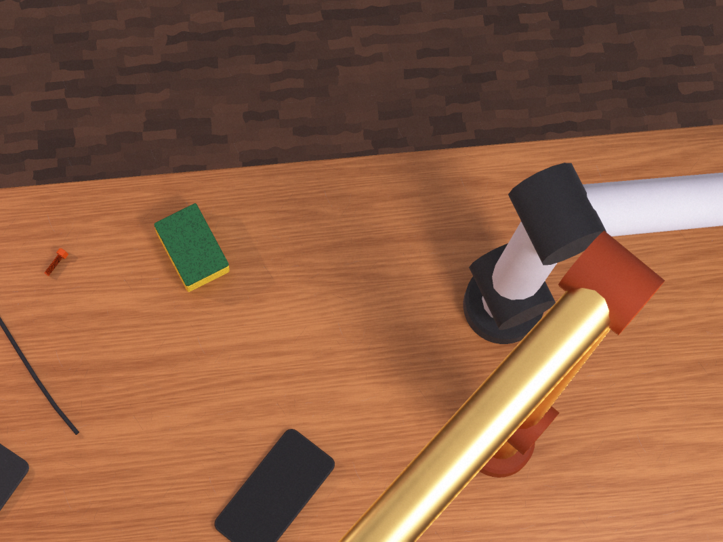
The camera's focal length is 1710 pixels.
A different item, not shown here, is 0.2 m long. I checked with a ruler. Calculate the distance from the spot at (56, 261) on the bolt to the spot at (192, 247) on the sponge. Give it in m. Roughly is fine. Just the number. 0.2
